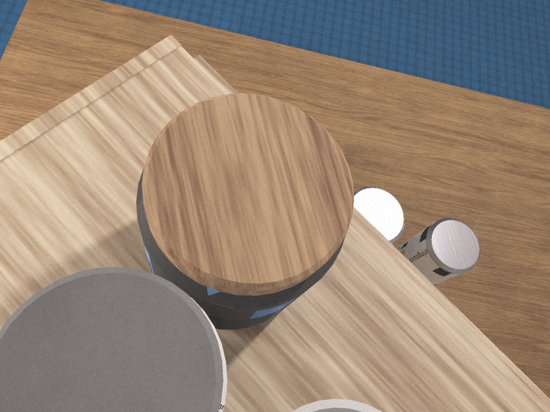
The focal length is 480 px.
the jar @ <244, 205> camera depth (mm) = 180
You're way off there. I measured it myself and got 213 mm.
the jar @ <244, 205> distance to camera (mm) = 213
